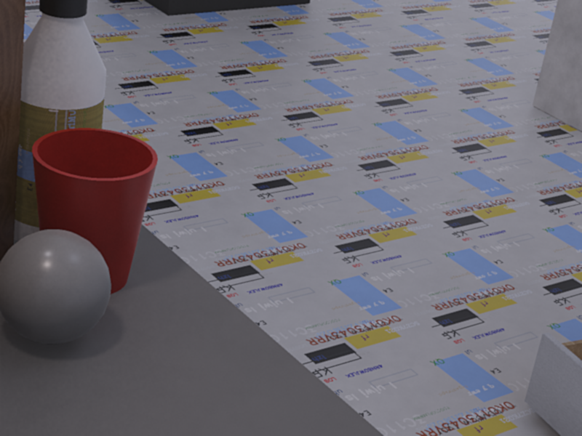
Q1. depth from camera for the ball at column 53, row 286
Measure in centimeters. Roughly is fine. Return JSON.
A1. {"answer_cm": 72}

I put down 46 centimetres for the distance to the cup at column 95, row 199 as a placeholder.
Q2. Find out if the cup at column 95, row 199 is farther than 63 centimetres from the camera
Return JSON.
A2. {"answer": true}

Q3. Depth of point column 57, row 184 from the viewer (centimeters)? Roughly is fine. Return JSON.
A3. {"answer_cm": 77}

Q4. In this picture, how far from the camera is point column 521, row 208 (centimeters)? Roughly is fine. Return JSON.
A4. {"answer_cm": 265}

